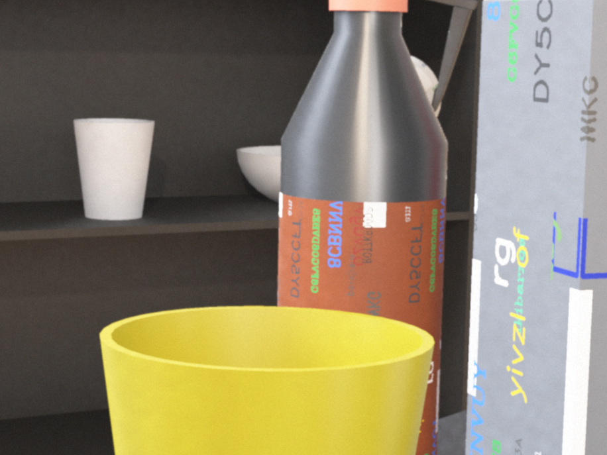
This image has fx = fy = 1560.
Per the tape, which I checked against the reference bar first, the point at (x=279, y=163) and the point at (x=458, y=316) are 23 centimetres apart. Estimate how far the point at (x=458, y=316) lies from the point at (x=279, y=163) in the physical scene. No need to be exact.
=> 23 centimetres
